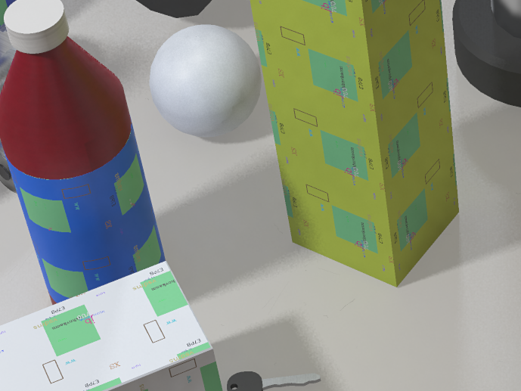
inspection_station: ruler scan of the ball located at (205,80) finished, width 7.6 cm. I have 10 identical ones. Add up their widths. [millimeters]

760 millimetres

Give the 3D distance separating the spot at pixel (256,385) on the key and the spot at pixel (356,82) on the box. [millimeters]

203 millimetres

